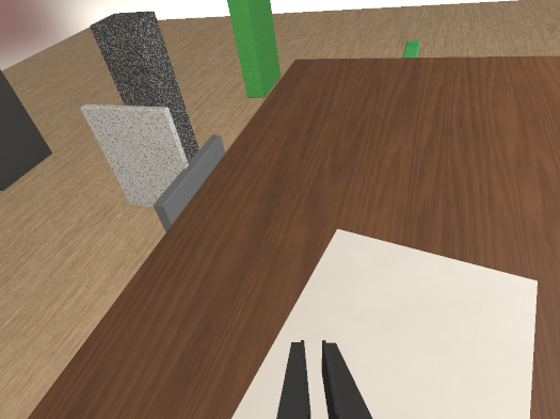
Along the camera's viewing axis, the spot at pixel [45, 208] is 215.6 centimeters out.
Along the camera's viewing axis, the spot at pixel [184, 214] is 63.5 centimeters out.
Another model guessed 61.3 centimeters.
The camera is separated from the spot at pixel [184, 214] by 63.5 centimeters.
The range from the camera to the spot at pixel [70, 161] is 251.5 centimeters.
